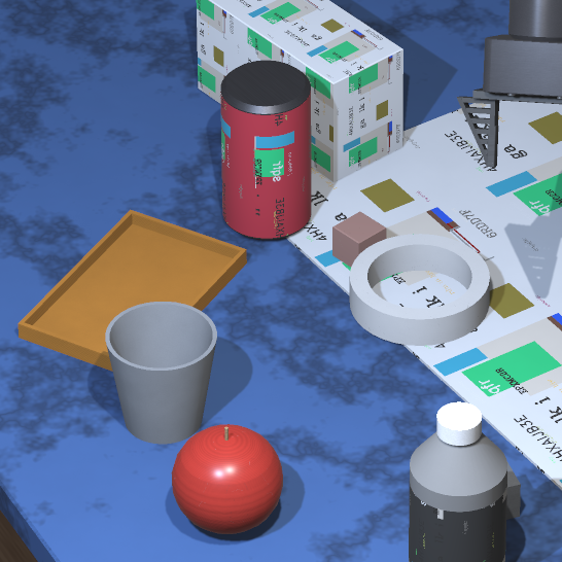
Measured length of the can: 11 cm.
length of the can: 11 cm
